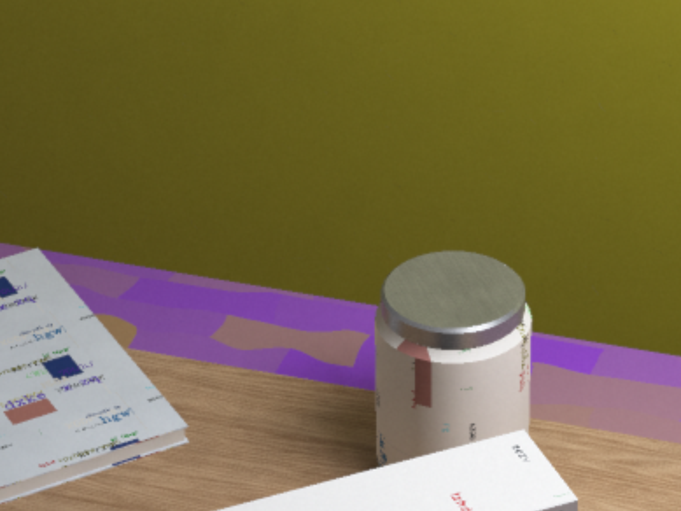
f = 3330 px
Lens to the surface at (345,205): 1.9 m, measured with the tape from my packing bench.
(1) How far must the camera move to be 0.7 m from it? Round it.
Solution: That would be 1.2 m.
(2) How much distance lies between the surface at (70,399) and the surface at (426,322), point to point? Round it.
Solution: From the surface at (70,399) to the surface at (426,322) it is 0.2 m.
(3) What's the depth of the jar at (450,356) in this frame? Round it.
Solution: The z-distance from the camera to the jar at (450,356) is 1.5 m.
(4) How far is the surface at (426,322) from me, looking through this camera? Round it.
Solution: The surface at (426,322) sits 1.5 m from the camera.
